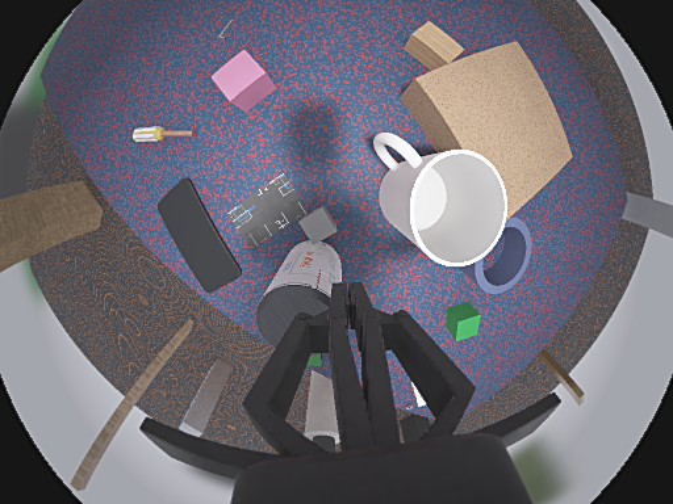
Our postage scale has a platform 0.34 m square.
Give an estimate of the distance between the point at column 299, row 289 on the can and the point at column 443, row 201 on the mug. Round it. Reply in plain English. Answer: Around 0.2 m, point to point.
